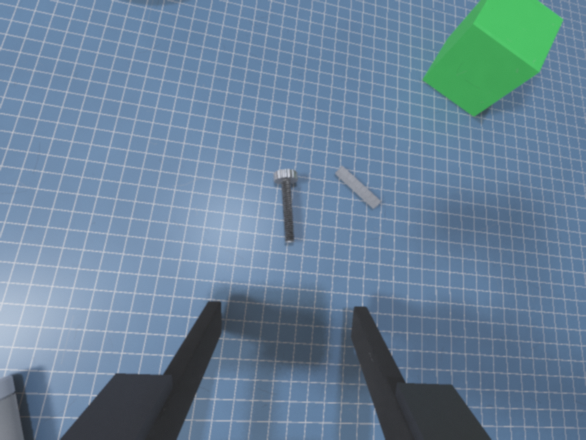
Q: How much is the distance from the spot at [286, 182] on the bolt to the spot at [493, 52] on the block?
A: 14.6 cm
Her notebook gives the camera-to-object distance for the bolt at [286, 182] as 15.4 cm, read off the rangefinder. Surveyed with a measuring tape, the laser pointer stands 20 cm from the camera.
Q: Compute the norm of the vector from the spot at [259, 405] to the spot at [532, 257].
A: 20.3 cm
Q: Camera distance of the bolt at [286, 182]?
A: 15.4 cm
